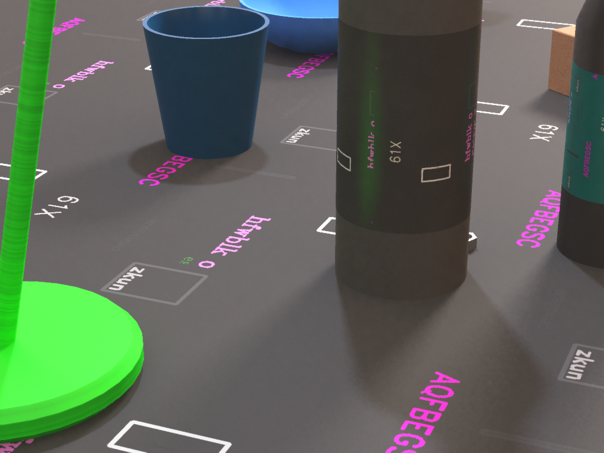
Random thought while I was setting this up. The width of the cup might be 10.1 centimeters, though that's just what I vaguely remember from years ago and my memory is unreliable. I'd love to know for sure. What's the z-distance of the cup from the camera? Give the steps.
Actual size ≈ 7.3 cm
Opposite edges: (154, 82), (260, 82)
Size in pixels = 260 - 154 = 106 px
Focal length ≈ 1330 px
Depth = focal length * actual size / size in pixels = 1330 * 7.3 / 106 = 91.6 cm
